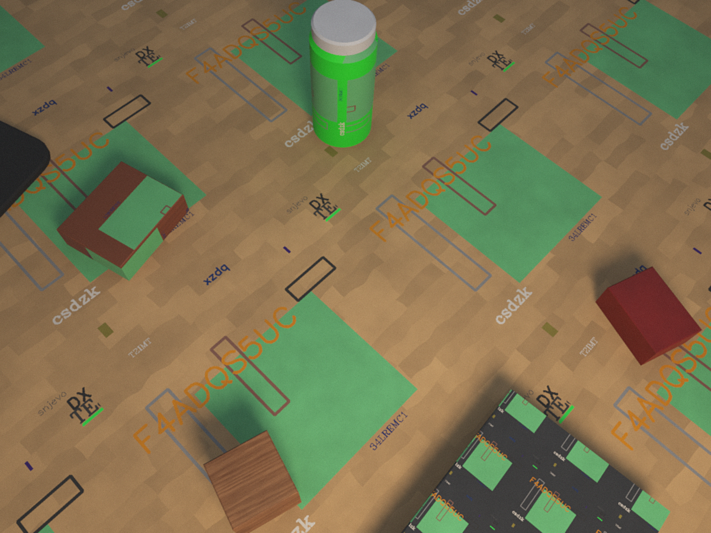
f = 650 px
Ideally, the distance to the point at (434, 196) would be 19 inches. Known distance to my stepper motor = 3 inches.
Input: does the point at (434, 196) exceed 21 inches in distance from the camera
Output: Yep.
